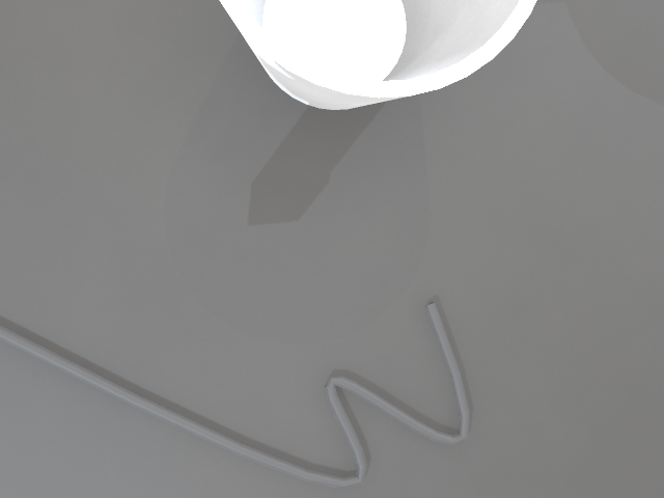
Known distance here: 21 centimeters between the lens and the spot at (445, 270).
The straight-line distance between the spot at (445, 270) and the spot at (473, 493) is 6.8 centimeters.
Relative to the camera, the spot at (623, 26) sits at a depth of 21.3 centimeters.
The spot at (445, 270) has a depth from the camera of 21 centimeters.
